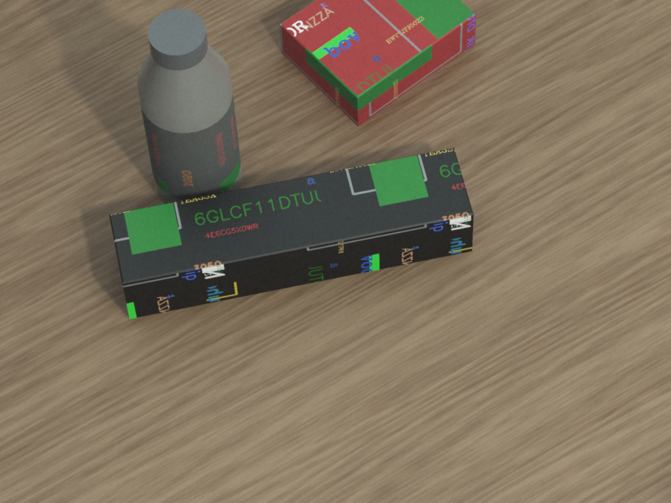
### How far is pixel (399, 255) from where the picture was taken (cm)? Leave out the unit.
123.4

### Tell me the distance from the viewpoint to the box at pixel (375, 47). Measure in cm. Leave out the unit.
128.6

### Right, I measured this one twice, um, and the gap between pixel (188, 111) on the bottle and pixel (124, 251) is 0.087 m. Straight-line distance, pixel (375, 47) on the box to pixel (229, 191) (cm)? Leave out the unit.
13.1

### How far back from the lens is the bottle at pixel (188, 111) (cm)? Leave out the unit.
118.8

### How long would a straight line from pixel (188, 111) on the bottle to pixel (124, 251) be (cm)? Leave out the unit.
8.7

